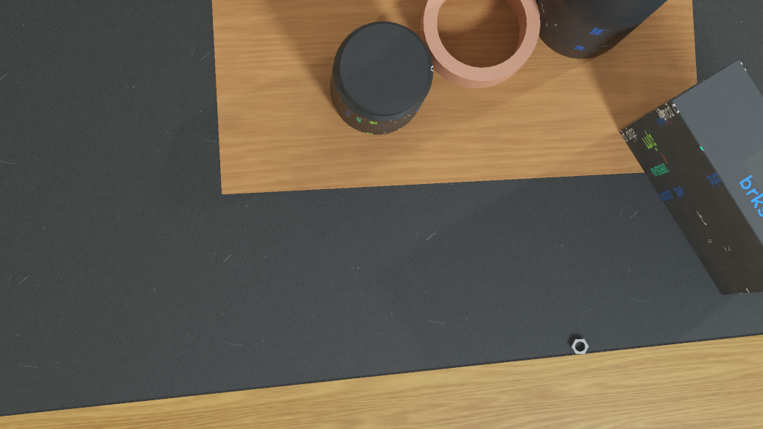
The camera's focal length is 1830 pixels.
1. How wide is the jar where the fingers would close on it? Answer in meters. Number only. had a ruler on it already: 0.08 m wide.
0.08
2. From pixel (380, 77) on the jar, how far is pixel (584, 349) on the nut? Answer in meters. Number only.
0.31
